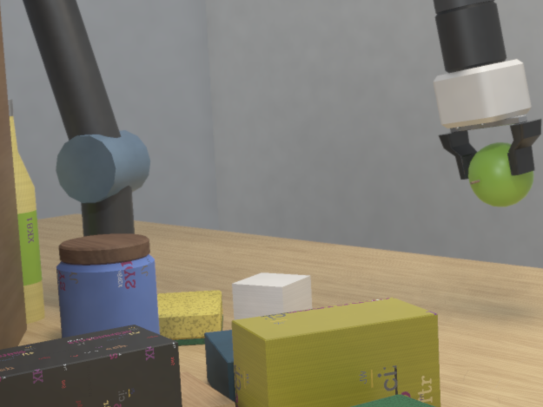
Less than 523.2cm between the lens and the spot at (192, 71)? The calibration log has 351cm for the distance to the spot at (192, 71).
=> Yes
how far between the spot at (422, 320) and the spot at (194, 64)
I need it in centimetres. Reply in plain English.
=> As the crow flies, the spot at (422, 320) to the spot at (194, 64) is 299.7cm.
